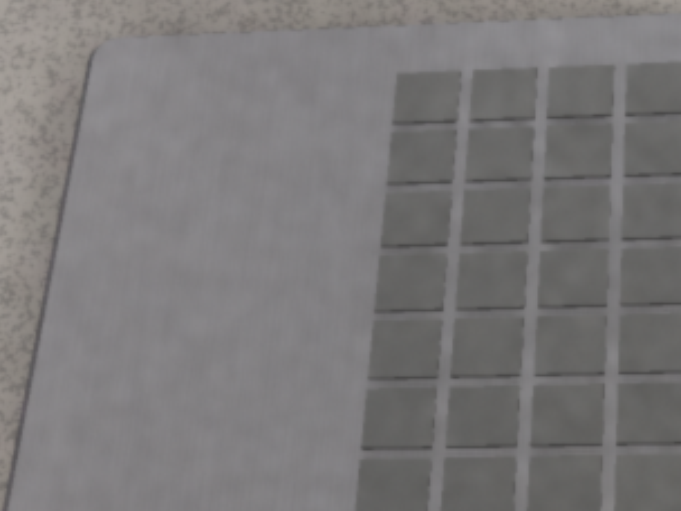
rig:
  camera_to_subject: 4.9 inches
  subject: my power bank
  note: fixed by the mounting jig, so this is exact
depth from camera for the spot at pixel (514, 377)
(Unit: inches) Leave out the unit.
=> 24.6
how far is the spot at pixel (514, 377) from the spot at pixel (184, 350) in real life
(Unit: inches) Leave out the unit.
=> 3.1
